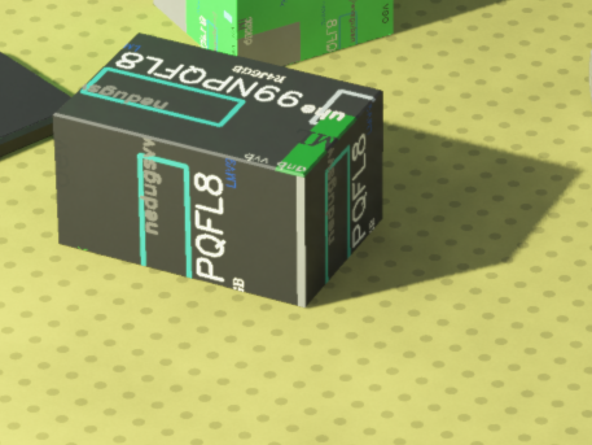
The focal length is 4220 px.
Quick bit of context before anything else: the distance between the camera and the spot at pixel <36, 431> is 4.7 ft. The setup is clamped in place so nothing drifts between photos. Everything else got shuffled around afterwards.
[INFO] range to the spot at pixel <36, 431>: 4.7 ft
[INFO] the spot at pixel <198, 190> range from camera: 4.9 ft
